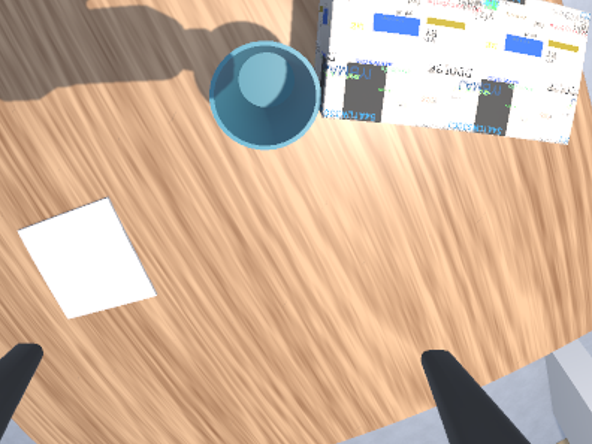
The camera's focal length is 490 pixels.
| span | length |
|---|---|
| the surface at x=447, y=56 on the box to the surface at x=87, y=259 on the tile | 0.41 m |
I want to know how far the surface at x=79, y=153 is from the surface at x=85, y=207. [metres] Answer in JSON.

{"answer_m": 0.057}

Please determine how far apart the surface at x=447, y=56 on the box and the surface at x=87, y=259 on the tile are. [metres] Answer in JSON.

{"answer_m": 0.41}

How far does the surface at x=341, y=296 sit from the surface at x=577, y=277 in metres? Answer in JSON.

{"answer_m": 0.304}

